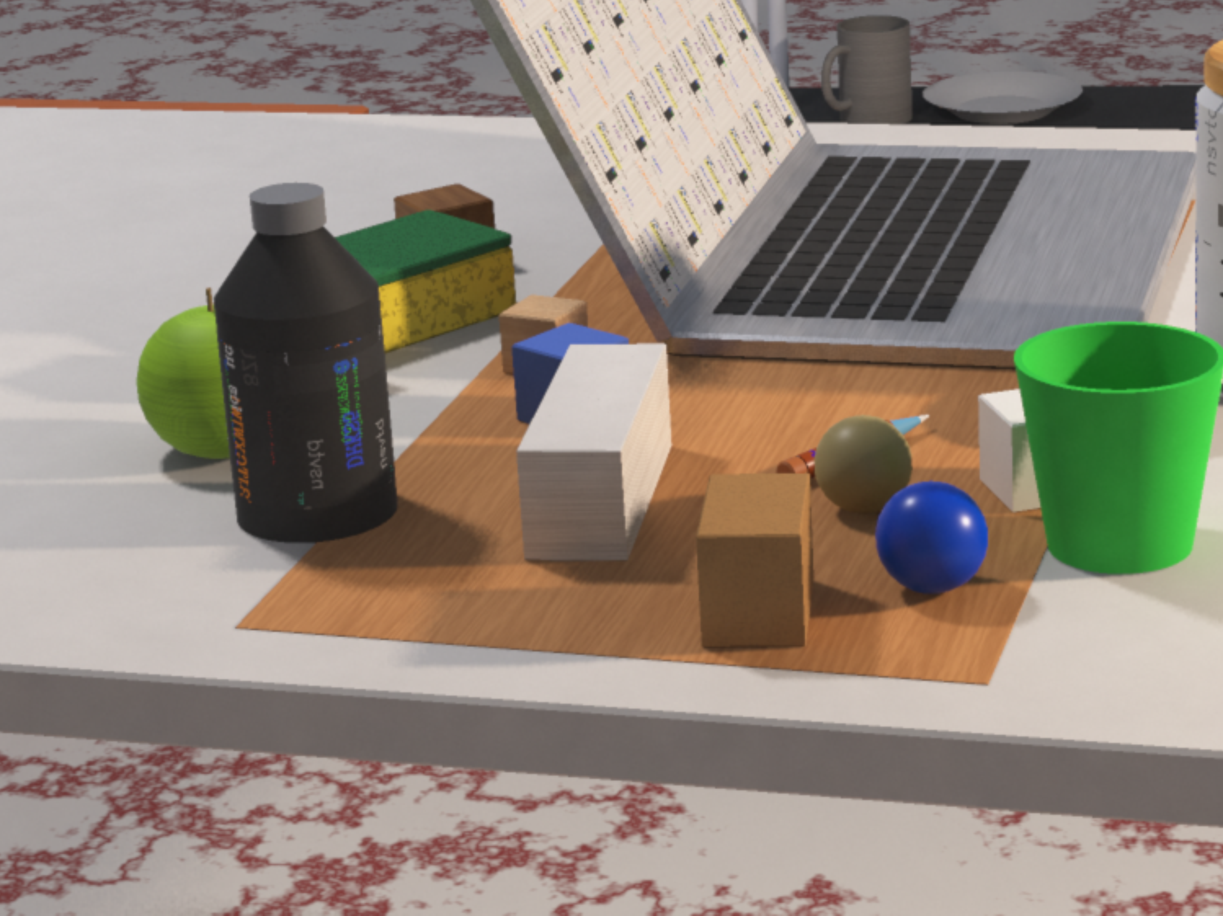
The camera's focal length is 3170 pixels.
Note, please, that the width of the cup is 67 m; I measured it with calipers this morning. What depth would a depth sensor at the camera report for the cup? approx. 1191 millimetres
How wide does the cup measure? That 67 m doesn't fit this picture. I'd estimate 67 millimetres.
